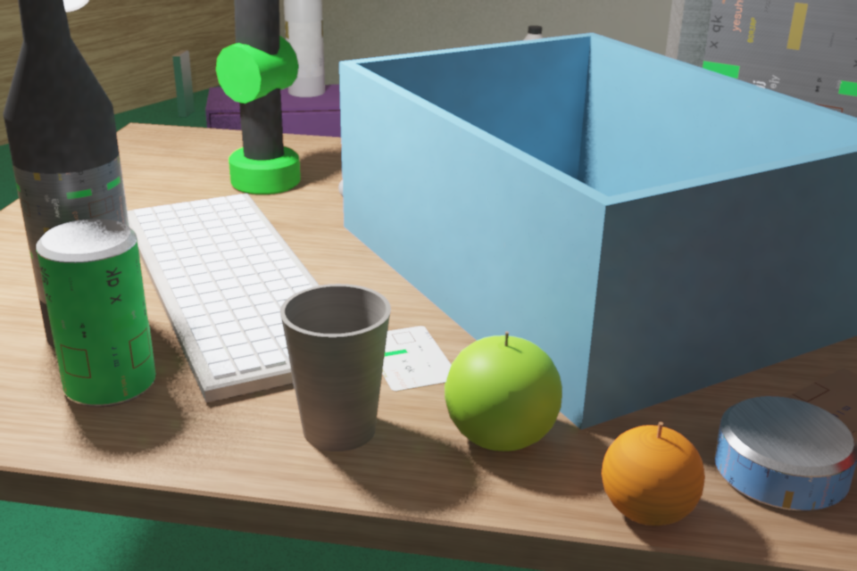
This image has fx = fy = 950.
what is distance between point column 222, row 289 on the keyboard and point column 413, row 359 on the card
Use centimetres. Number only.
18.6
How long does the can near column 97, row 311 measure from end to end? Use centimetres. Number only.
13.3
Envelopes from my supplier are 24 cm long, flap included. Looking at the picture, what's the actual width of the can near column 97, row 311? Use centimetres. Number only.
6.4
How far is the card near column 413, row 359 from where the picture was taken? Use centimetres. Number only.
74.9
